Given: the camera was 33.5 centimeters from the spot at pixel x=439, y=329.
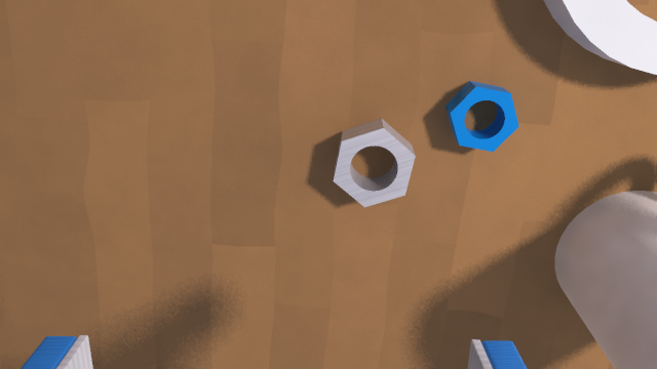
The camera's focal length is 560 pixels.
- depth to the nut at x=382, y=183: 29 centimeters
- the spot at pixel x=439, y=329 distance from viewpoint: 33.5 centimeters
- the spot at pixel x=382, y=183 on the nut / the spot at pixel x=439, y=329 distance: 10.6 centimeters
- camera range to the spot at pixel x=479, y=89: 26.7 centimeters
